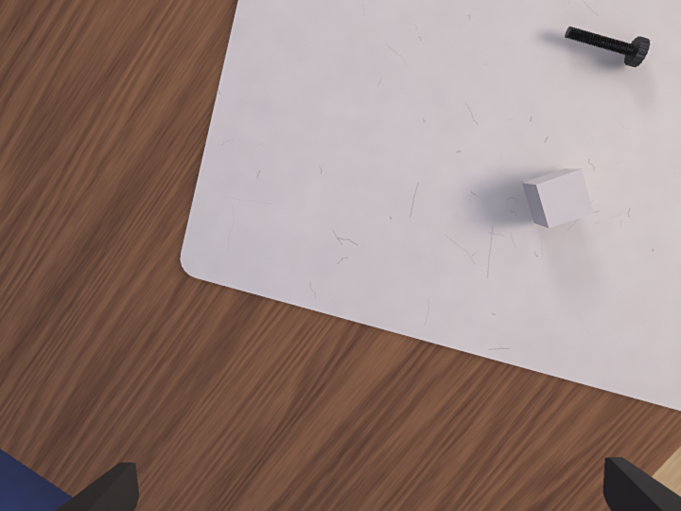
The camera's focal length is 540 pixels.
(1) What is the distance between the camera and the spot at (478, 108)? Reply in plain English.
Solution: It's roughly 29.1 cm from the lens.
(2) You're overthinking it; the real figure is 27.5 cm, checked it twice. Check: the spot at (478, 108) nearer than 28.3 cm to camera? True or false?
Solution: true
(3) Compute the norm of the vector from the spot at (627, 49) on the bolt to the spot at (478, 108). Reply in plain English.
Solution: I get 7.3 cm.
